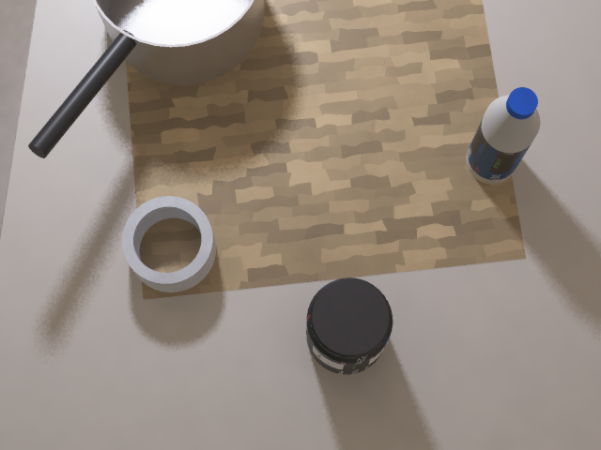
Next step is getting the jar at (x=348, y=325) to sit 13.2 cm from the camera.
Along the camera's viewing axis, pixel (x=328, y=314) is 107.9 cm out.
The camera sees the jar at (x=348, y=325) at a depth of 107.5 cm.
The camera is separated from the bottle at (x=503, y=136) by 110.6 cm.
